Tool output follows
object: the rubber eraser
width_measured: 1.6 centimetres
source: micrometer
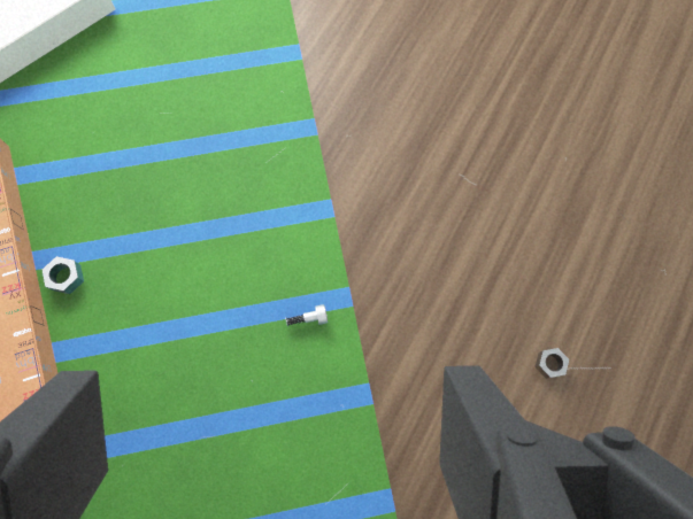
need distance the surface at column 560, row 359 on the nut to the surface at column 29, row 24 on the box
I get 40 centimetres.
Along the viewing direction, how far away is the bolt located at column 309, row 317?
Depth: 35.3 centimetres.
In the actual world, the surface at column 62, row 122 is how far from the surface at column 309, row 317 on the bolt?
~21.4 centimetres
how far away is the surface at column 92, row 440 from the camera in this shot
About 11.7 centimetres from the camera.
